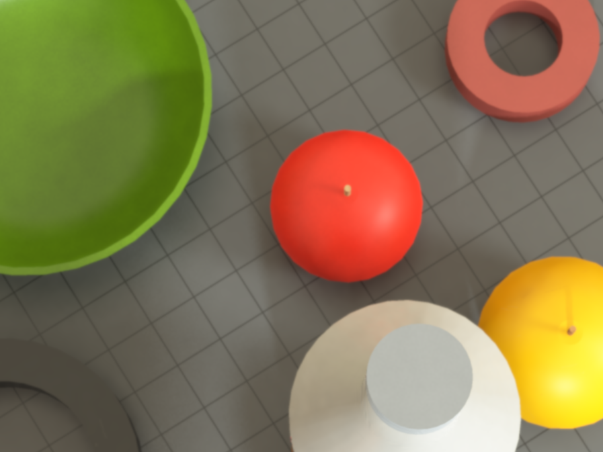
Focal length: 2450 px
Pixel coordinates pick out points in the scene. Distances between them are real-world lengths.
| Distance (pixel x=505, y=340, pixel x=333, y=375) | 0.18 meters |
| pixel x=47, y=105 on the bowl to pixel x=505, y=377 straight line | 0.29 meters |
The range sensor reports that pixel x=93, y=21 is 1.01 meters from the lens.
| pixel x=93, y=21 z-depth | 1.01 meters |
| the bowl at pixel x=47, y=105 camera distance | 1.01 meters |
